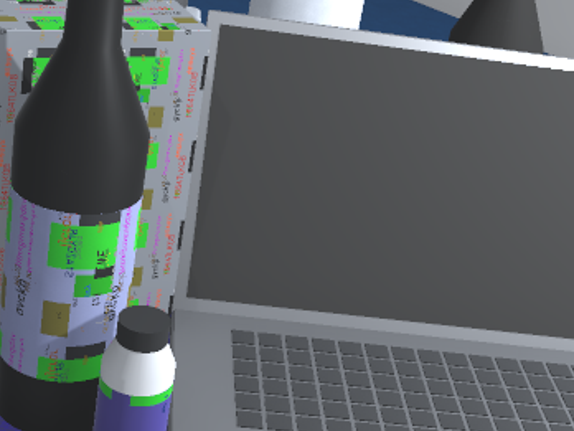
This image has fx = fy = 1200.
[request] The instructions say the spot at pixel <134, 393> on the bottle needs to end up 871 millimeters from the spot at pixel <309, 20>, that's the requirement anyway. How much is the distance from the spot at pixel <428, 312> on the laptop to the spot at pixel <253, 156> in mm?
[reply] 171
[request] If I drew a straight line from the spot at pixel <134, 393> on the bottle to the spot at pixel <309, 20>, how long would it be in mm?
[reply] 352
